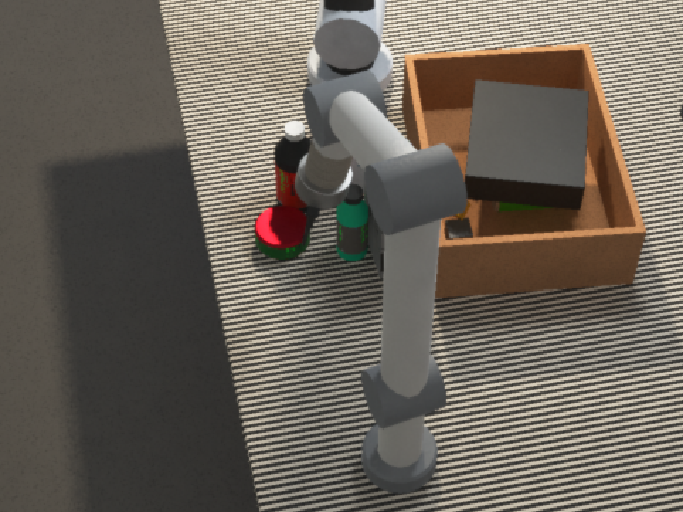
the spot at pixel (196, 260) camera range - 3 meters
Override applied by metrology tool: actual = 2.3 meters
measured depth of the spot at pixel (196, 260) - 2.3 meters
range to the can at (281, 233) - 1.6 meters
